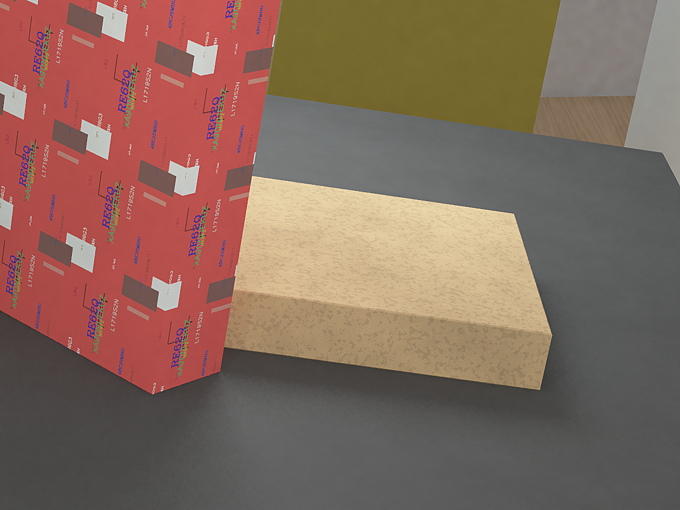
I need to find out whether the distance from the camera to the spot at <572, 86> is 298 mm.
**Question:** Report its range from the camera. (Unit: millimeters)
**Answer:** 4745

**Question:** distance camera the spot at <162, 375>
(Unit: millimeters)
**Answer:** 1189

